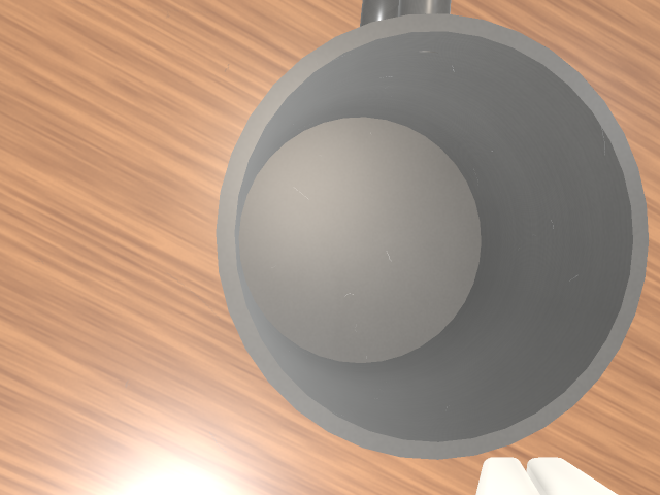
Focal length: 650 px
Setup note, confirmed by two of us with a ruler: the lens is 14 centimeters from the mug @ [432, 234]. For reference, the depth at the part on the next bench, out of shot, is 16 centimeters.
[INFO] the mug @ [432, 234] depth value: 14 centimeters
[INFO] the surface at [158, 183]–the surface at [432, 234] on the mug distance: 6 centimeters
